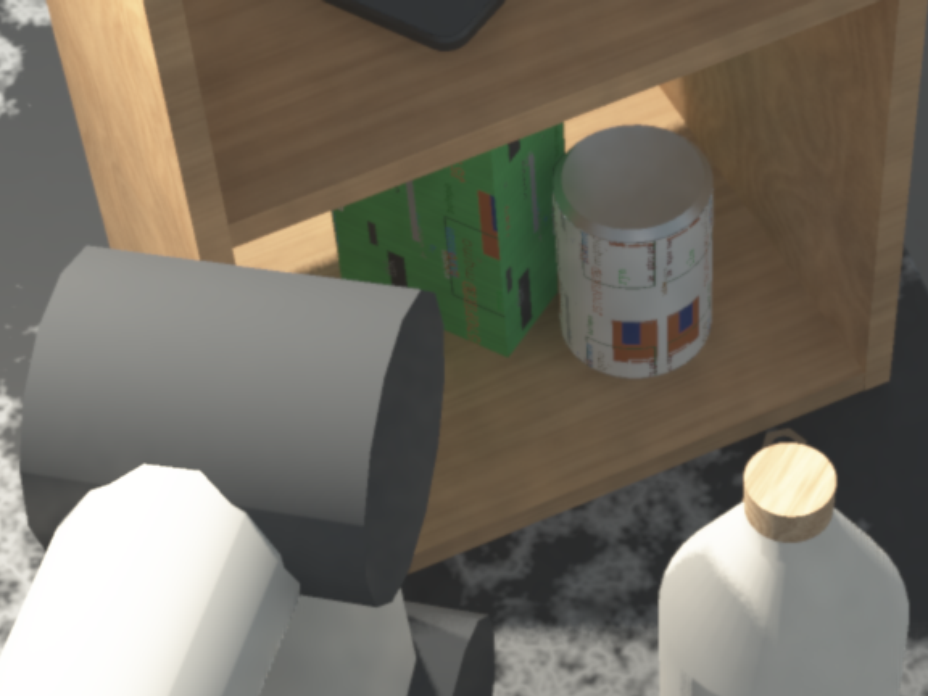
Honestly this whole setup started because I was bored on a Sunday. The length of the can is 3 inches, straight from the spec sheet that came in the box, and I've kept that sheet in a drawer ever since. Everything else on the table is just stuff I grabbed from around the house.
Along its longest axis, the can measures 3 inches.
